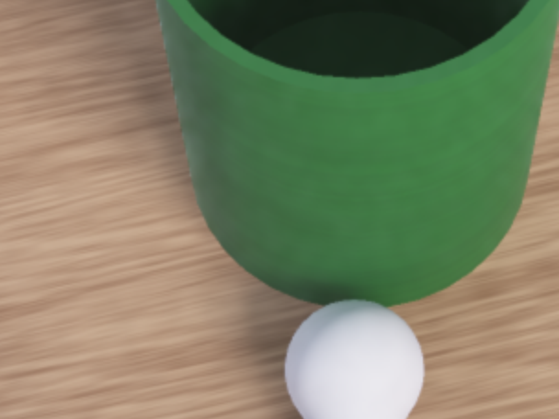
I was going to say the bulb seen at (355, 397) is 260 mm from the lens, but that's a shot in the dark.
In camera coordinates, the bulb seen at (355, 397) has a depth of 342 mm.
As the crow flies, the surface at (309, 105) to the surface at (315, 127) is 8 mm.
